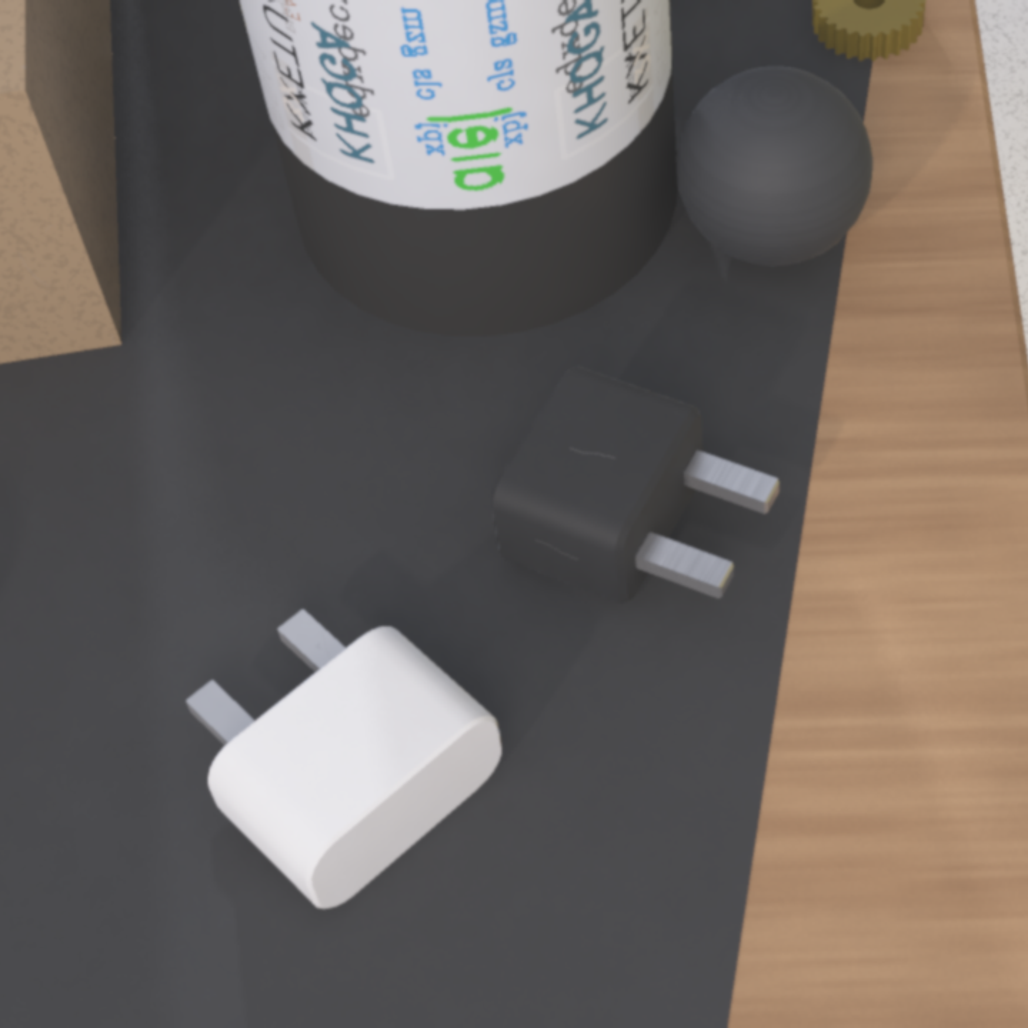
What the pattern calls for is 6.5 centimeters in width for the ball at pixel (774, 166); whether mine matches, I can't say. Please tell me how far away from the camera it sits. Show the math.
True span ≈ 4.2 cm
Edges: (704, 236), (844, 95)
Span in the image = √((844 − 704)² + (236 − 95)²) = 199 px
Focal length ≈ 2130 px
Depth = focal length × true span ÷ span in the image = 2130 × 4.2 ÷ 199 = 45.0 cm
